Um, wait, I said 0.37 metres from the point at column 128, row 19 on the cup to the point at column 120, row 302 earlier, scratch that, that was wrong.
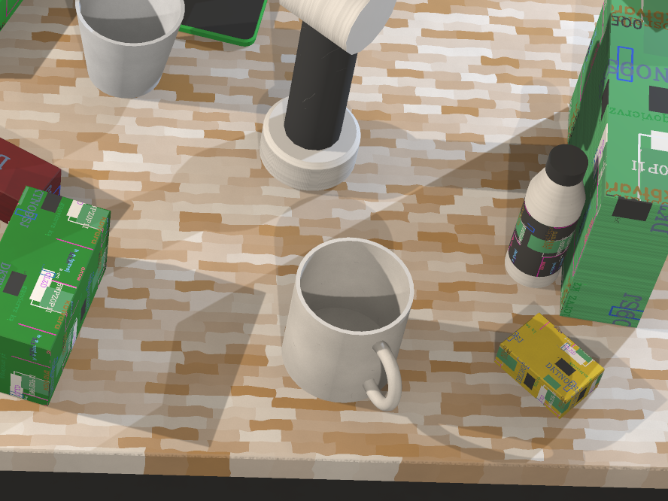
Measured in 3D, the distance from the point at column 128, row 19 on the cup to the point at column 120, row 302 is 0.26 metres.
